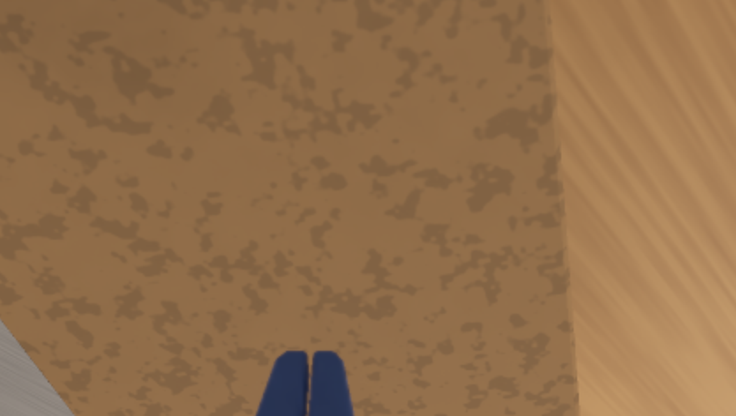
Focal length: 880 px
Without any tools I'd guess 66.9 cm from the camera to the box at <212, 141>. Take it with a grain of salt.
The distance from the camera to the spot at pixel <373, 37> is 11.5 cm.
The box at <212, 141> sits 12.7 cm from the camera.
